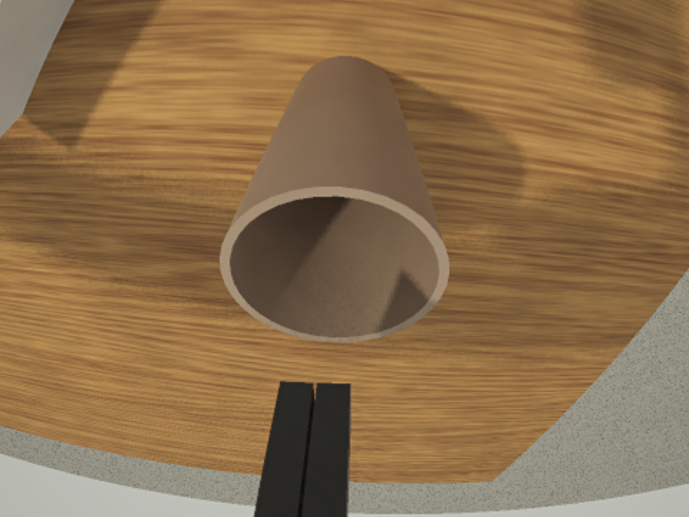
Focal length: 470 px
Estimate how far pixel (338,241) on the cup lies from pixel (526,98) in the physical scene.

11.5 centimetres

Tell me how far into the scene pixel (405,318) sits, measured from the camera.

15.3 centimetres

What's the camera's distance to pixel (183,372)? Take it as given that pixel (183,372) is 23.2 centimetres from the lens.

23.2 centimetres

